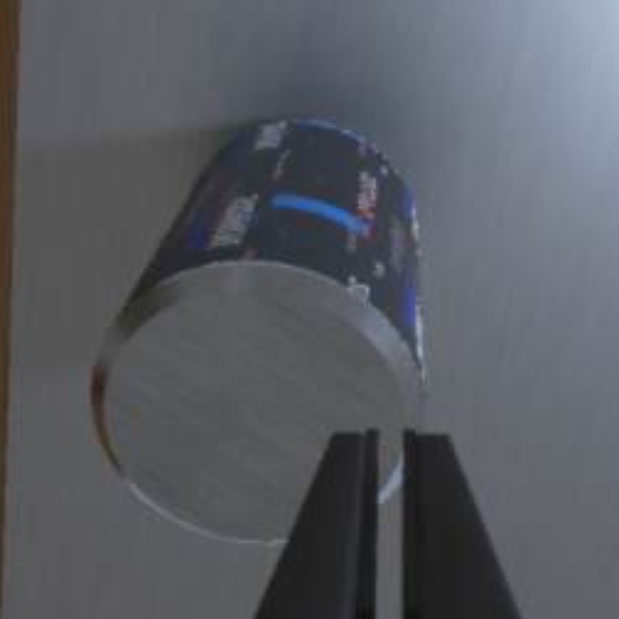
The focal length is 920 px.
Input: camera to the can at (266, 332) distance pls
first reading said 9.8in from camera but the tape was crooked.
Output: 7.7in.
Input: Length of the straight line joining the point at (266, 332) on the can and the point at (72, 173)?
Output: 5.3in.
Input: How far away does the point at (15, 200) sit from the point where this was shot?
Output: 12.1in.
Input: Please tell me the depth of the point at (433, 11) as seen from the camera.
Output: 10.4in.
